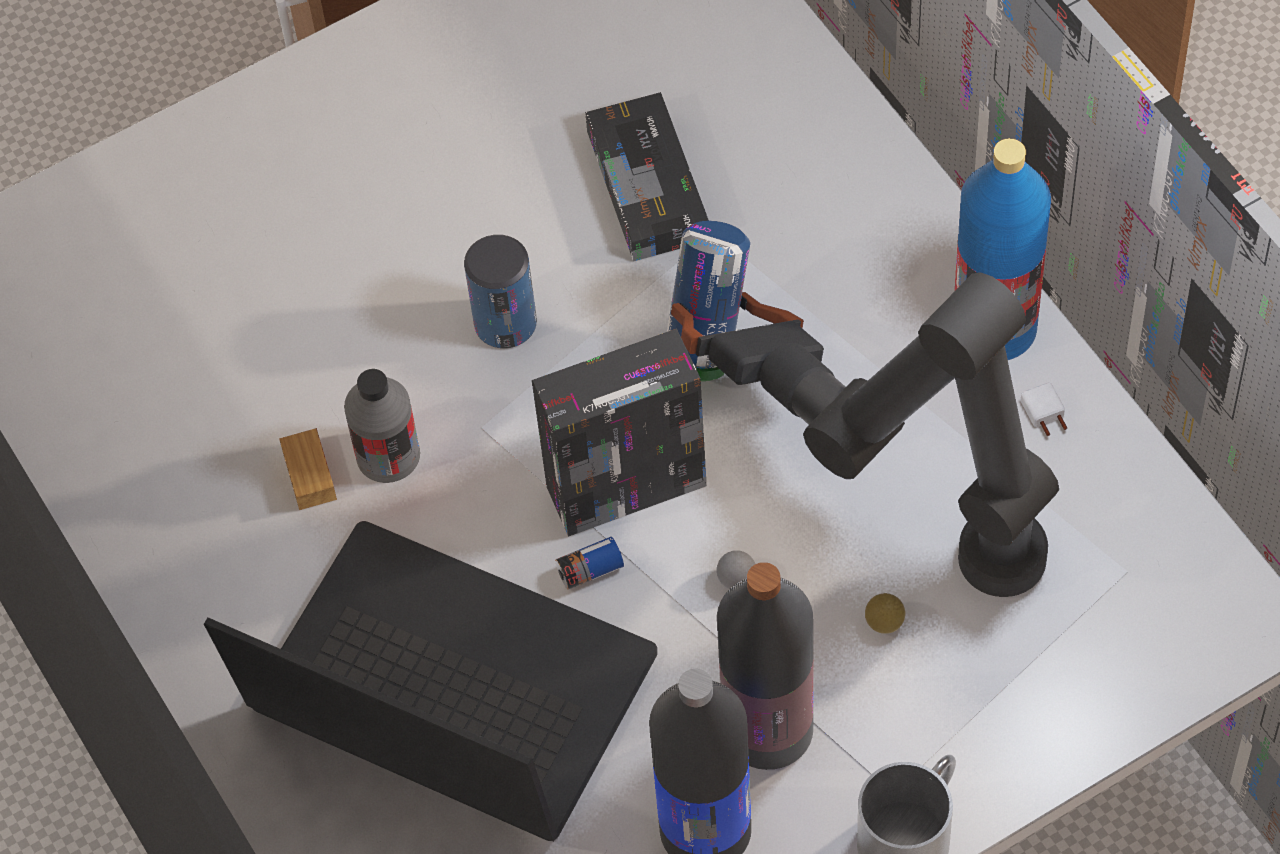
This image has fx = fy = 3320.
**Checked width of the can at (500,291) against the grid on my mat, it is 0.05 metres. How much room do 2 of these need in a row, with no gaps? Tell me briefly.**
That would be 0.1 metres.

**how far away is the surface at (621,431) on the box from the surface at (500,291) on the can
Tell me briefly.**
Straight line: 0.19 metres.

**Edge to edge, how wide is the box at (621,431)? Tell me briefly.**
0.13 metres wide.

